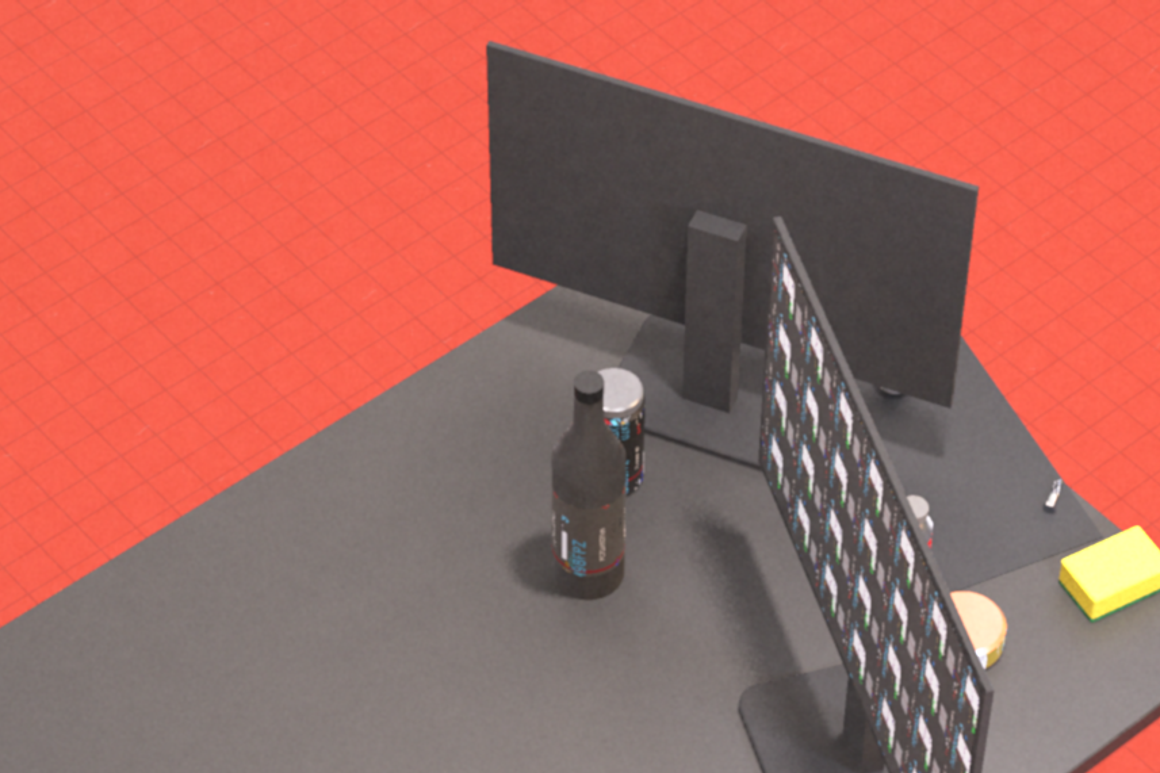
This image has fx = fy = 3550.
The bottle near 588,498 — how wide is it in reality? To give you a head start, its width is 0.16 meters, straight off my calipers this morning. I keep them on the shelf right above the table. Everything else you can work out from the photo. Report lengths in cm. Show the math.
True size ≈ 16.0 cm (from the question)
No estimate is needed, so the answer is 16.0 cm.
